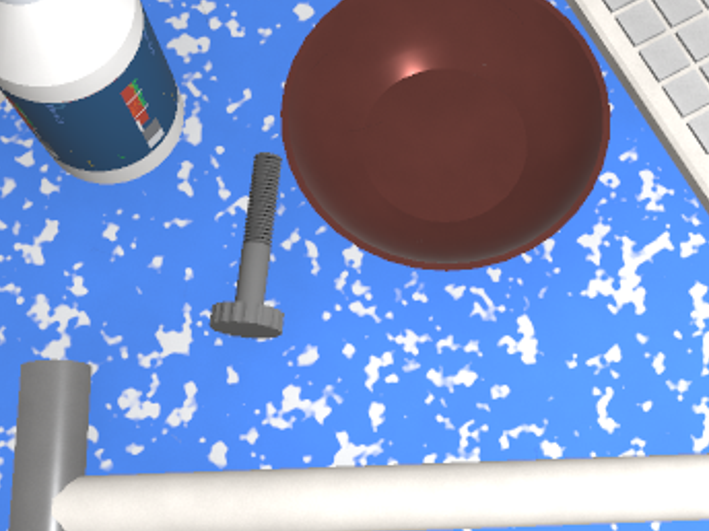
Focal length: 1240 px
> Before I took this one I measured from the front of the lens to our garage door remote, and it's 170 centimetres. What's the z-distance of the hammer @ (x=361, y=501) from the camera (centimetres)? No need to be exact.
46
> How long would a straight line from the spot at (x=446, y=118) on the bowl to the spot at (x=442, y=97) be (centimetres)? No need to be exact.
1
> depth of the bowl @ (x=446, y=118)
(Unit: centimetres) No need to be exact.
53
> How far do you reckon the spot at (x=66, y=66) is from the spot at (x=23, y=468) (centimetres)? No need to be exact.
15
